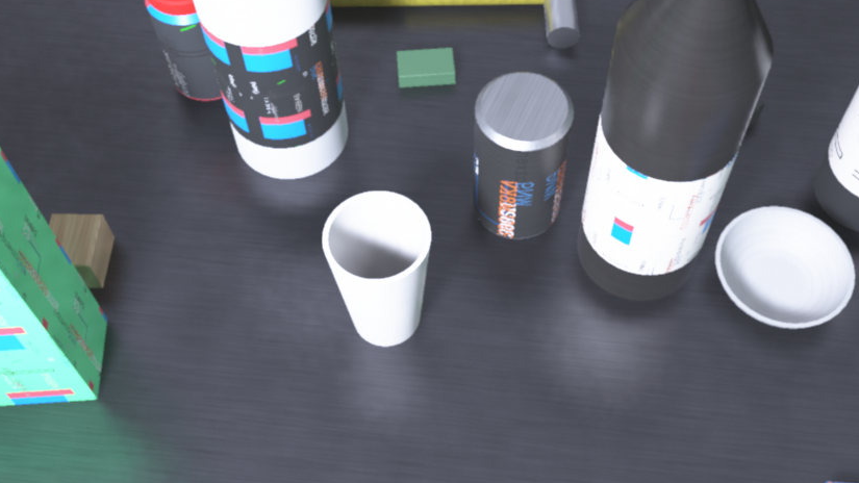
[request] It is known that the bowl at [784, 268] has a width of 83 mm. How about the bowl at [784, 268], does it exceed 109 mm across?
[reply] no
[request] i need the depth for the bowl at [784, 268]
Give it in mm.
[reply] It's 670 mm away.
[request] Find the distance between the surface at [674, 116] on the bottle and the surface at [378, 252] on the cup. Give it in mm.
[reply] I get 209 mm.
